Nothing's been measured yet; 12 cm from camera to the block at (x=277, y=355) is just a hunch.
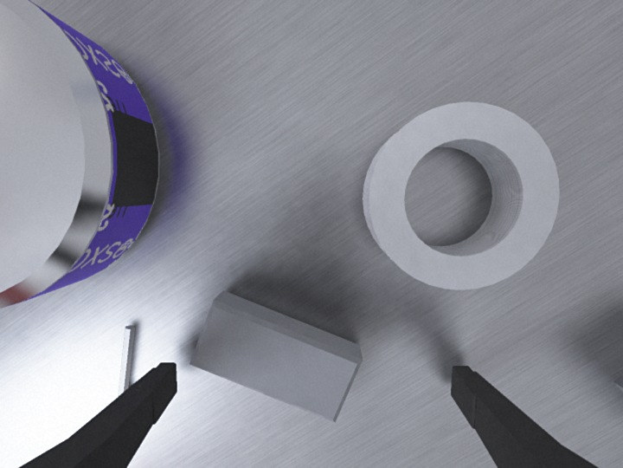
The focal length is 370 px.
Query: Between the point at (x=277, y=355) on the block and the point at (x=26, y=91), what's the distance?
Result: Approximately 9.5 cm.
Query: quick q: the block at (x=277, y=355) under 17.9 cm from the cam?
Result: Yes.
